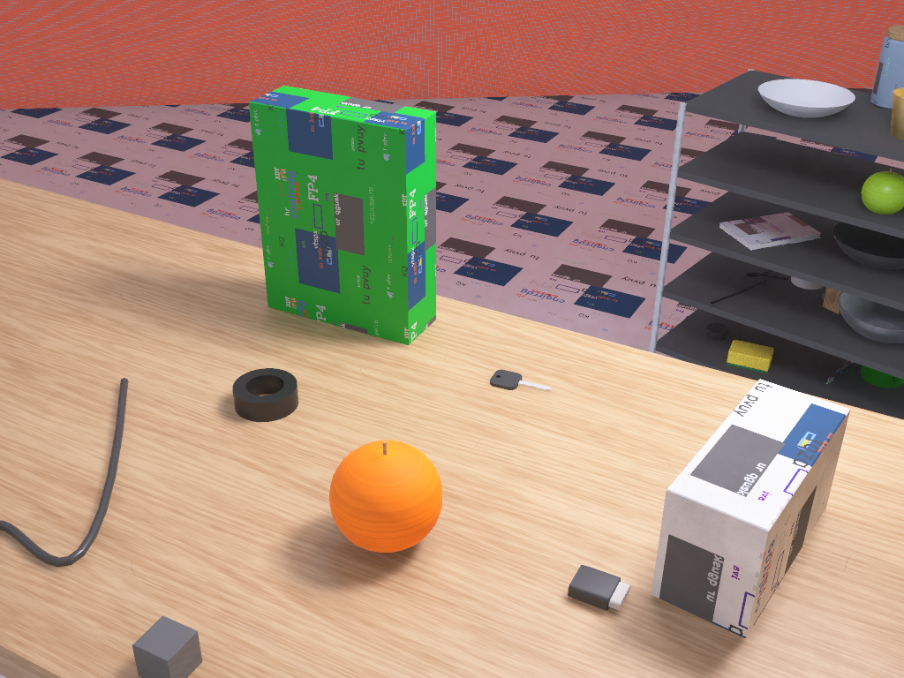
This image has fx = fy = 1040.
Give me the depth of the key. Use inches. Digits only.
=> 35.9
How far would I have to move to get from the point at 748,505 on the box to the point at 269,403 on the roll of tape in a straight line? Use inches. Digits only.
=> 15.8
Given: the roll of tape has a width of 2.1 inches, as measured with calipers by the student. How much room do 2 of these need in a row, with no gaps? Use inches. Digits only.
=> 4.2
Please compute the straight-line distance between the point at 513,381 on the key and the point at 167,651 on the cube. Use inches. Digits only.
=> 15.8
